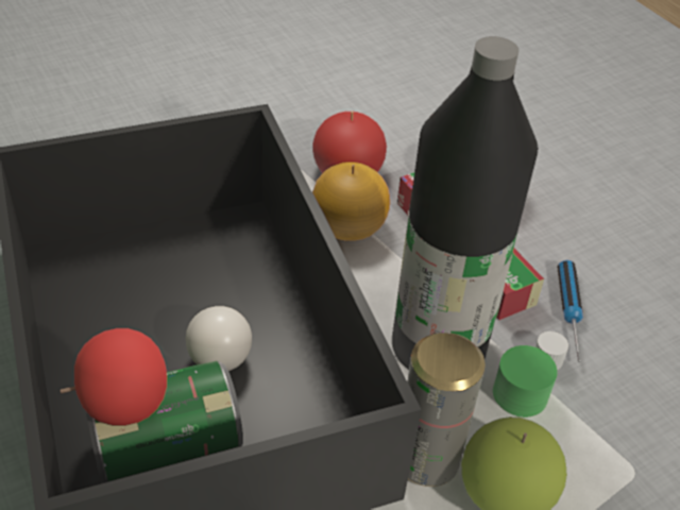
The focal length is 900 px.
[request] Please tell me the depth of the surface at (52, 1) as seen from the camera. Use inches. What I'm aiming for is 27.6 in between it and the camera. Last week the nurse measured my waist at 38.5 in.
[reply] The camera is 48.5 in from the surface at (52, 1).
